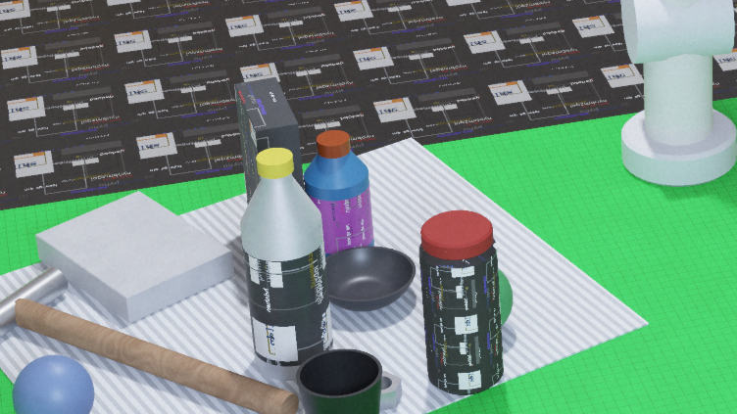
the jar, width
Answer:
6 cm
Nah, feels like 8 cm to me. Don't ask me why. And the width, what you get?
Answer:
6 cm
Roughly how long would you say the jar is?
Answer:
16 cm
